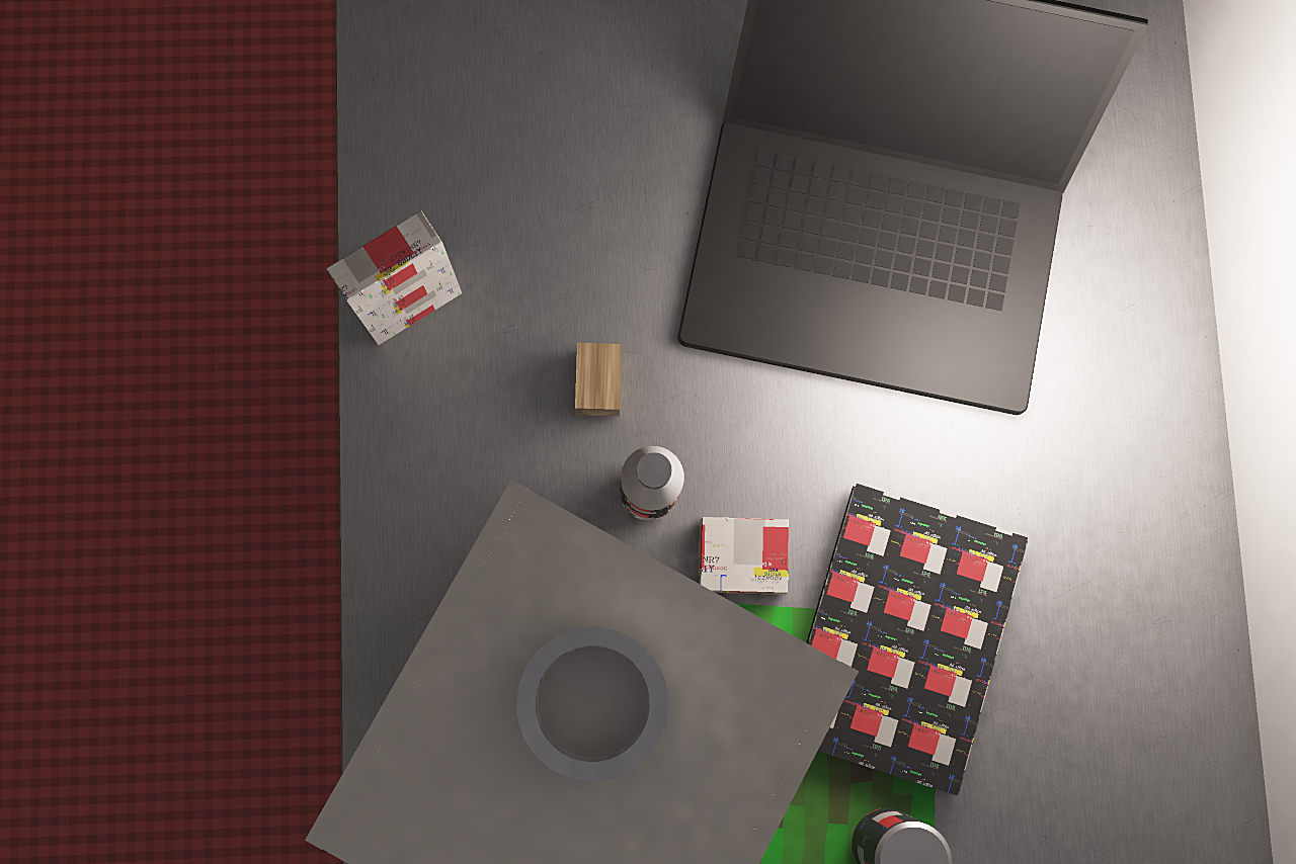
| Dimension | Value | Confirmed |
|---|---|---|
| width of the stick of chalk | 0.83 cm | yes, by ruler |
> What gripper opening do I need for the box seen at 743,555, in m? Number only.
0.08
